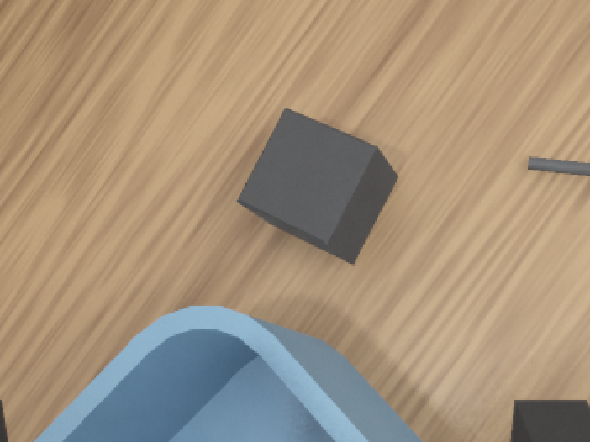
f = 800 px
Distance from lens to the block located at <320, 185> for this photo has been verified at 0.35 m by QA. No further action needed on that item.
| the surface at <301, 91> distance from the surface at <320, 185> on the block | 0.09 m |
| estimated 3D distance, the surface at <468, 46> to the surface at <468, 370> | 0.16 m |
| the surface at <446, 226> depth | 0.38 m |
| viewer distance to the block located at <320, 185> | 0.35 m |
